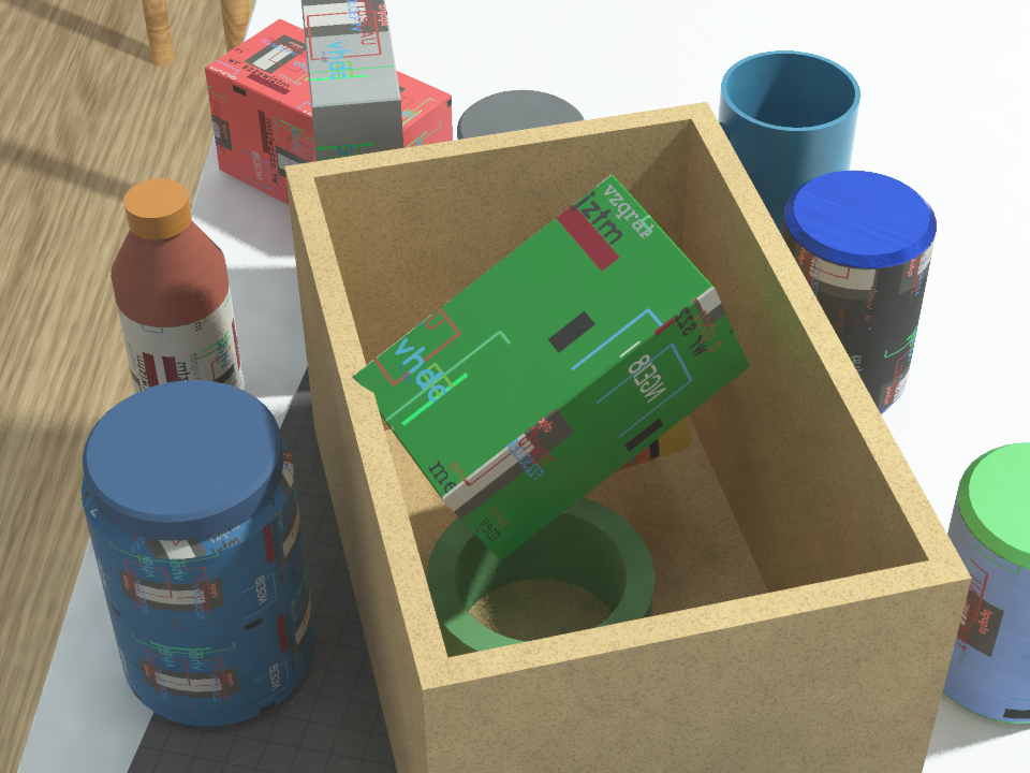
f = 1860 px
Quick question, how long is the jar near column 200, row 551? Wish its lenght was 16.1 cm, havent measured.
about 15.3 cm
